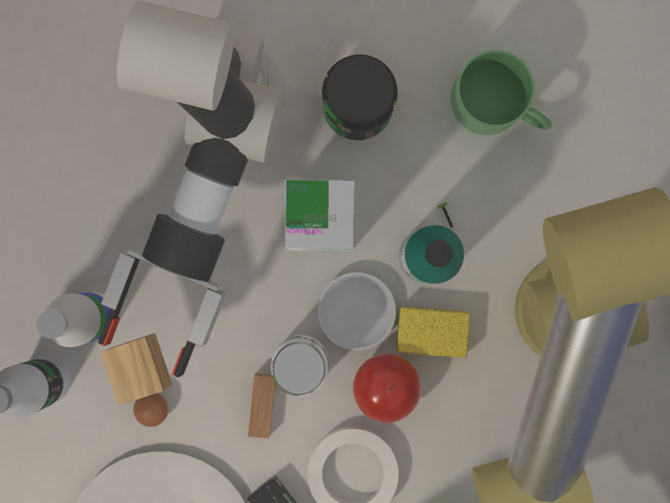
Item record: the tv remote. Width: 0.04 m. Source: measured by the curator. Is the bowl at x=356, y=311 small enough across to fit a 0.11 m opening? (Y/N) Y
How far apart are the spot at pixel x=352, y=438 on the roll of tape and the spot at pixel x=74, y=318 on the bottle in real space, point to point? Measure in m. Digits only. 0.38
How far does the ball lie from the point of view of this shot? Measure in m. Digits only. 1.47
